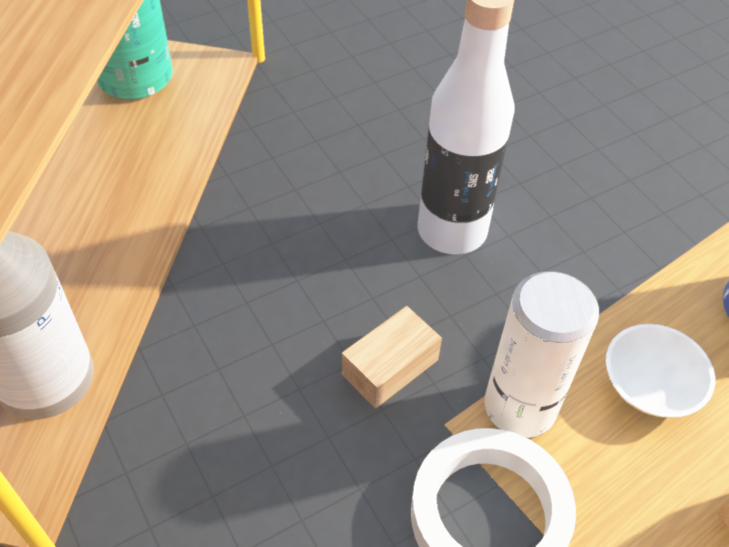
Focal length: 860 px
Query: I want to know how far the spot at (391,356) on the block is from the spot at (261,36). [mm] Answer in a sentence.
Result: The distance from the spot at (391,356) on the block to the spot at (261,36) is 384mm.
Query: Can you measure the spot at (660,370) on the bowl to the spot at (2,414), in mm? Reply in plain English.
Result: Straight-line distance, the spot at (660,370) on the bowl to the spot at (2,414): 483mm.
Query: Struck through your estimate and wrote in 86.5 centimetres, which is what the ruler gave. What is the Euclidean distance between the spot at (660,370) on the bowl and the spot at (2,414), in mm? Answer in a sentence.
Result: The Euclidean distance from the spot at (660,370) on the bowl to the spot at (2,414) measures 865mm.
